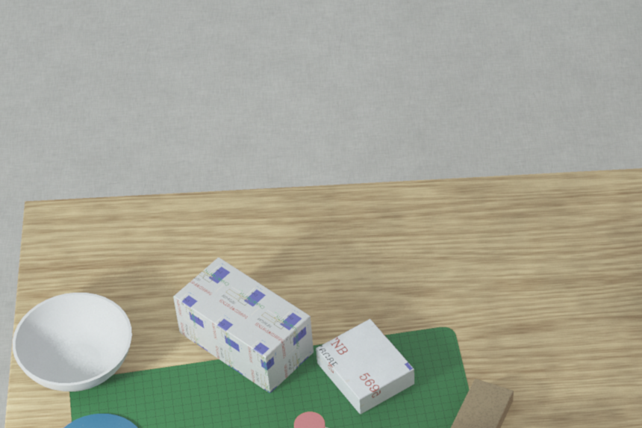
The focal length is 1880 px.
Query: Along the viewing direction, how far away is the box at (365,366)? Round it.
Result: 207 cm
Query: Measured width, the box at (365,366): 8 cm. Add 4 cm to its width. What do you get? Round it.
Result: 12 cm
